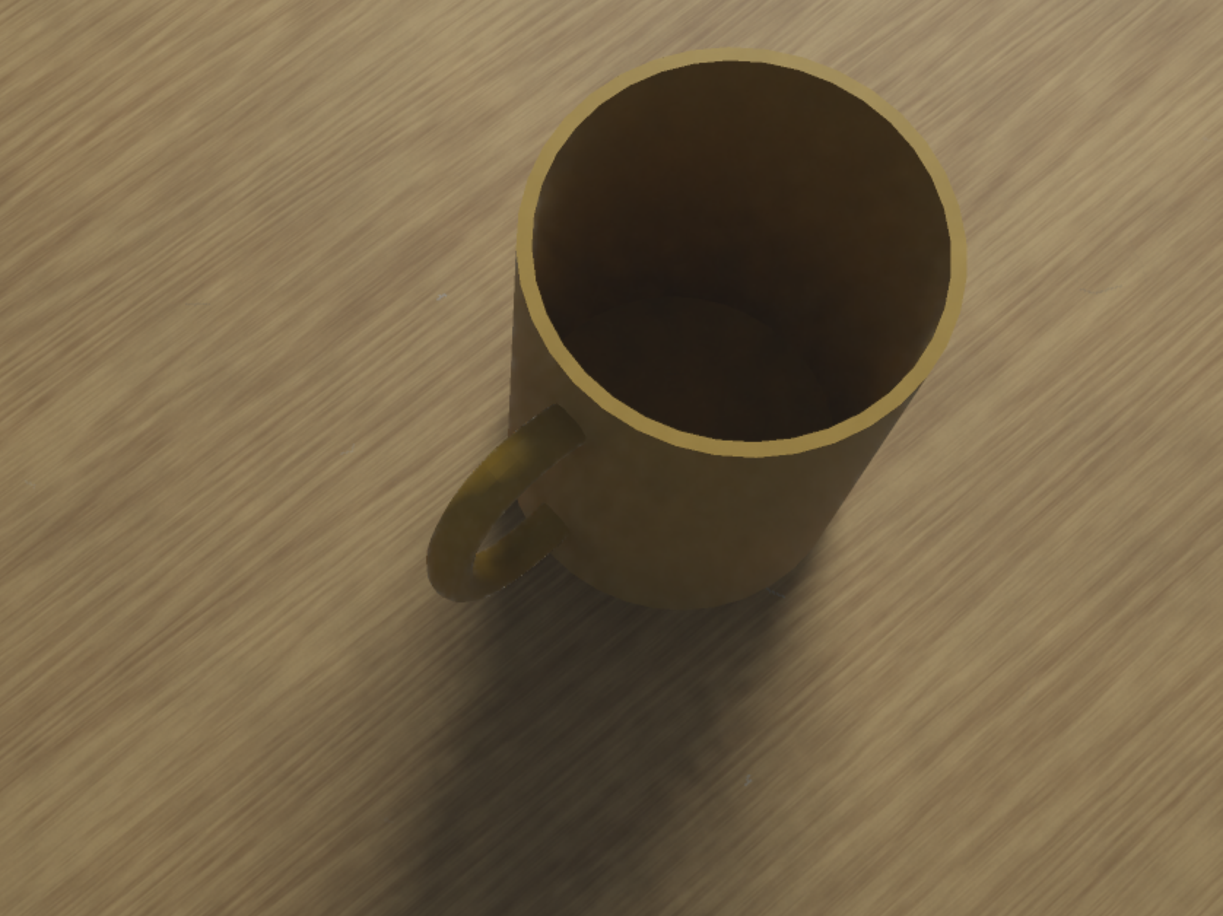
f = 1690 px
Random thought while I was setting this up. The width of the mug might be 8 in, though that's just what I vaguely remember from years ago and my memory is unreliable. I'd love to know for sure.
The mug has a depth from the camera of 17 in.
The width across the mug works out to 3 in.
